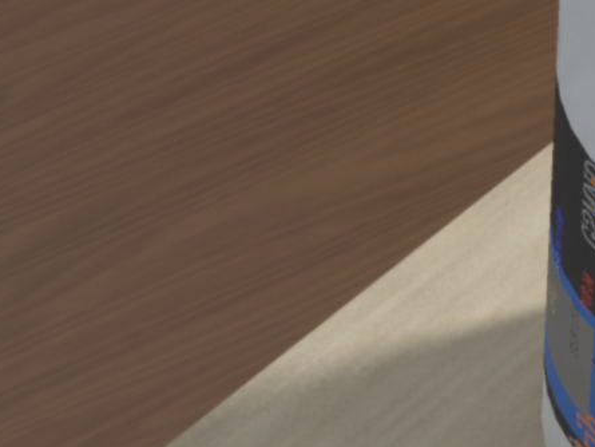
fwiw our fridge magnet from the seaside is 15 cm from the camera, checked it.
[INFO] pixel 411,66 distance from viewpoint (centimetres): 208
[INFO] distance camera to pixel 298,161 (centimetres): 204
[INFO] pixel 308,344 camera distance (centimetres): 47
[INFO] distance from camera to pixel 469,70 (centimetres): 208
